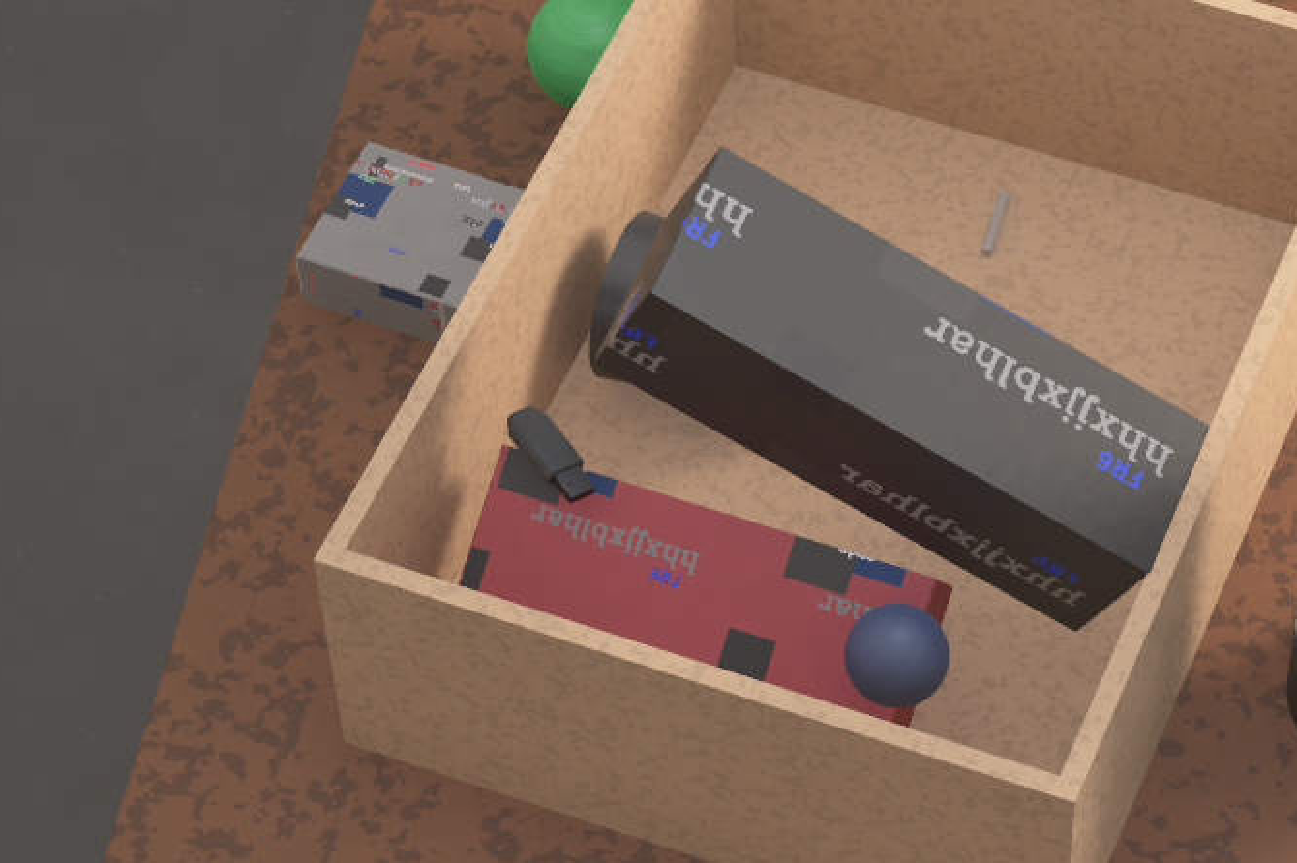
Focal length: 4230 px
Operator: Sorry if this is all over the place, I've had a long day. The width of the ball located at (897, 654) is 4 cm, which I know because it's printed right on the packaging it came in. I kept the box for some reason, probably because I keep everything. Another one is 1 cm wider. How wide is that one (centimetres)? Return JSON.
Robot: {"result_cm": 5}
